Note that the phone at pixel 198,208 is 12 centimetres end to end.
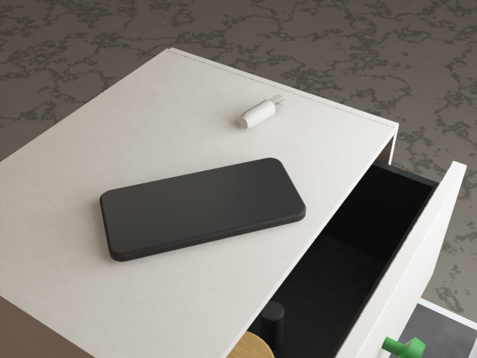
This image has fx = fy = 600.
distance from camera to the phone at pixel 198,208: 36.6 centimetres.
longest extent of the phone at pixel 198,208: 12 centimetres.
